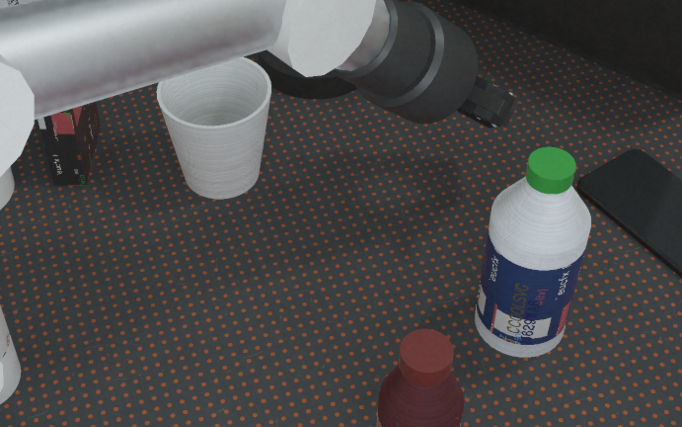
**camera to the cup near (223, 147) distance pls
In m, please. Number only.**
0.866

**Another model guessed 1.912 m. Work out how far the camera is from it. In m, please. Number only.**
0.866

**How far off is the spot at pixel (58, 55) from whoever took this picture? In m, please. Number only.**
0.522

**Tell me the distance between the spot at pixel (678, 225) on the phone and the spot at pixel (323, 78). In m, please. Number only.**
0.323

